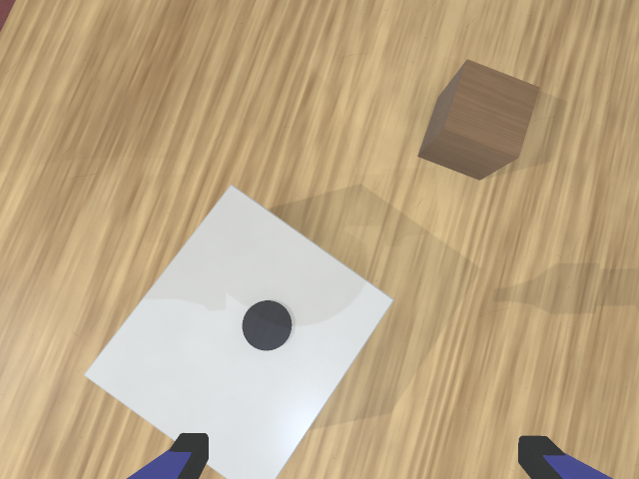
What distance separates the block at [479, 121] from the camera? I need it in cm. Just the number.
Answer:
26.2
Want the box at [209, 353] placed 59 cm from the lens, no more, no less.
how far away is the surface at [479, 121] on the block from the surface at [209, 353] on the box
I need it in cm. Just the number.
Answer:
22.5
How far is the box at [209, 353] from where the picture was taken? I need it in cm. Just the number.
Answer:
20
